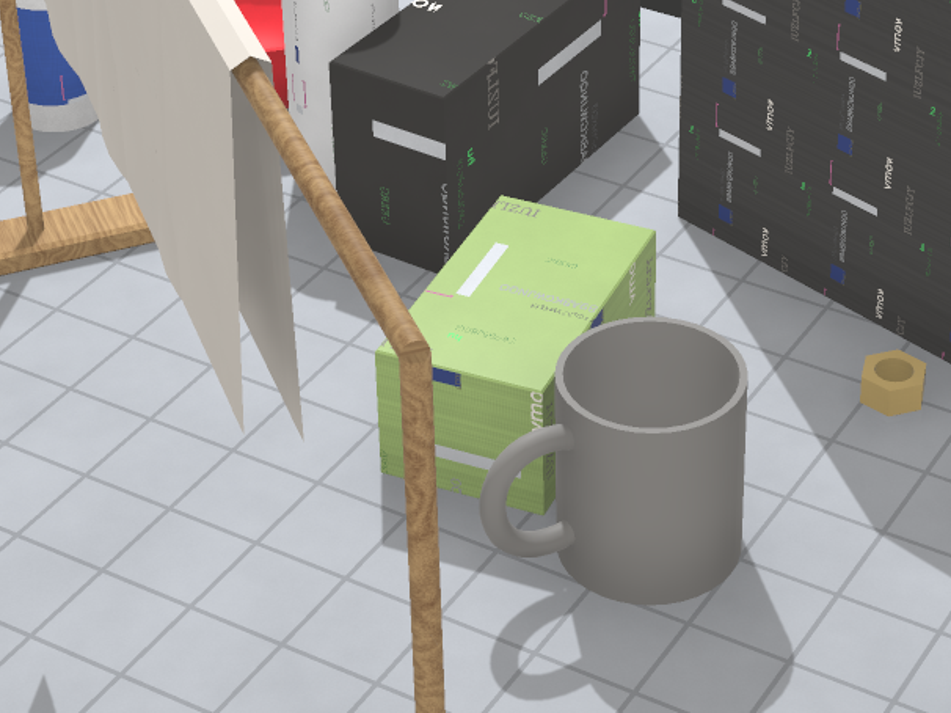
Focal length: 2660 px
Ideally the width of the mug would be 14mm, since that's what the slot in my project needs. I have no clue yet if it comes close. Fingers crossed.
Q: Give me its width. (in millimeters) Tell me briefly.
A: I'd estimate 93mm.
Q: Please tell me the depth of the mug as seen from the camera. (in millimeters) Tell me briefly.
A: About 979mm.
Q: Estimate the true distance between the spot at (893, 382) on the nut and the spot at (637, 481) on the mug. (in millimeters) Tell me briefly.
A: I get 169mm.
